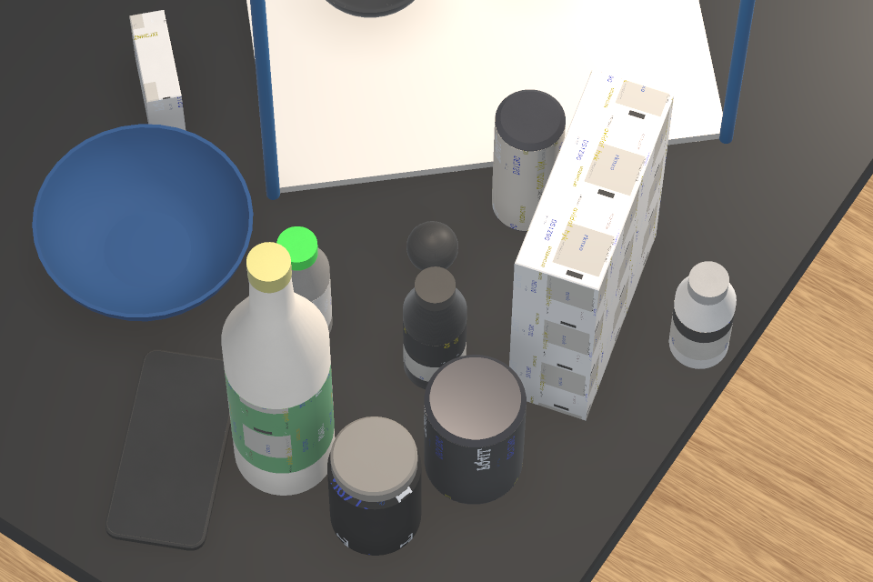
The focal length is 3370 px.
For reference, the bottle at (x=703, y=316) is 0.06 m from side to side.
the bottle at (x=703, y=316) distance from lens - 3.31 m
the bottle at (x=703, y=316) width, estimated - 0.06 m
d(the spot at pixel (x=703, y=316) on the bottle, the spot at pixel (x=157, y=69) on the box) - 0.62 m
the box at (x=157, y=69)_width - 0.04 m
